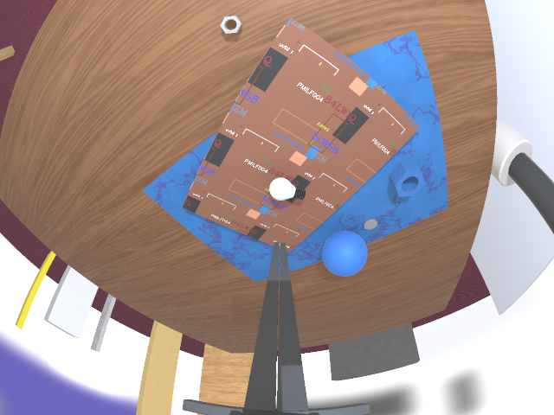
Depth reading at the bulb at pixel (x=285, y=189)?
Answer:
Roughly 23.5 cm
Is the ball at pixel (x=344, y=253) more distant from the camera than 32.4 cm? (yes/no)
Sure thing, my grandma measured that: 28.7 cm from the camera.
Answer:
No
